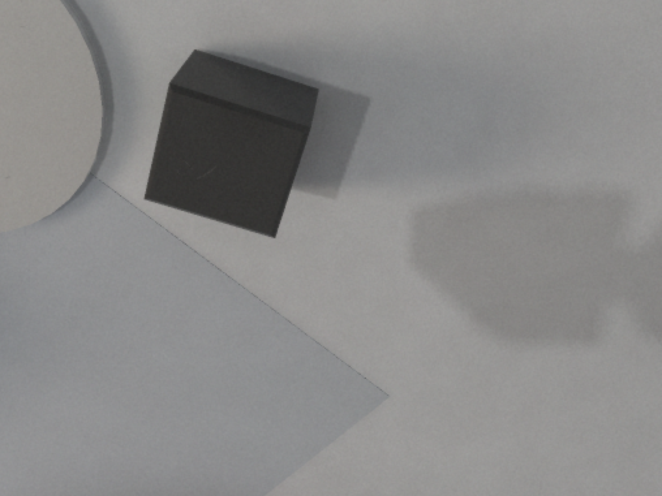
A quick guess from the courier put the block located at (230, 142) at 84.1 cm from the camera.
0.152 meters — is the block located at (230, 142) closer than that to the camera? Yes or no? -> no
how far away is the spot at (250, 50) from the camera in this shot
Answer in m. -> 0.202
